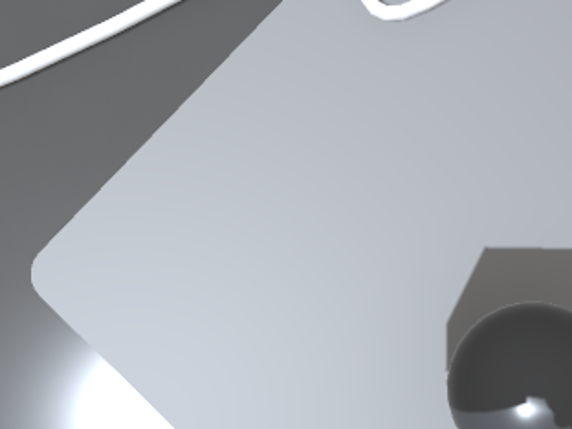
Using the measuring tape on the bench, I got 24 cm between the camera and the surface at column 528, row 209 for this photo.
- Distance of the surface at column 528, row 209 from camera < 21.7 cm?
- No.
